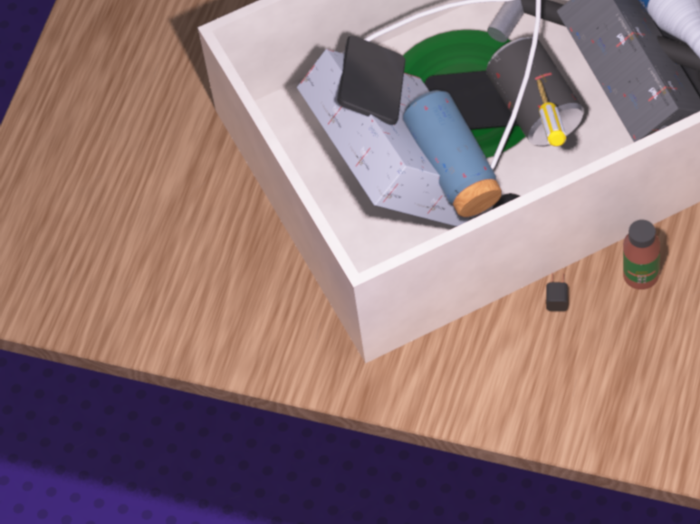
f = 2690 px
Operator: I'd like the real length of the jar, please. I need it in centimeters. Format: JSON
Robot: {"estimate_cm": 15}
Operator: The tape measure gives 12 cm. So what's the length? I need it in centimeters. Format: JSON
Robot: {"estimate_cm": 12}
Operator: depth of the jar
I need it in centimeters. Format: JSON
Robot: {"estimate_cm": 243}
